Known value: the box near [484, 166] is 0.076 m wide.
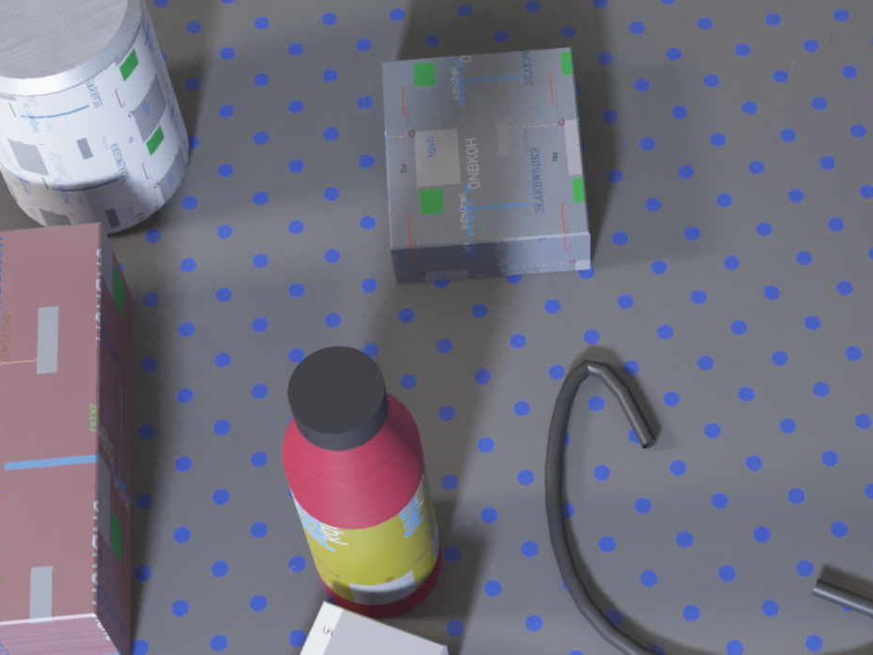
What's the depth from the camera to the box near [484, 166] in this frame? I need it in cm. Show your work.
Physical size = 7.6 cm (from the question)
Edge pixels: (387, 173), (581, 158)
Apparent size = sqrt((581 - 387)**2 + (173 - 158)**2) = 195 px
Focal length ~ 2170 px
Depth = focal length * physical size / apparent size = 2170 * 7.6 / 195 = 84.6 cm
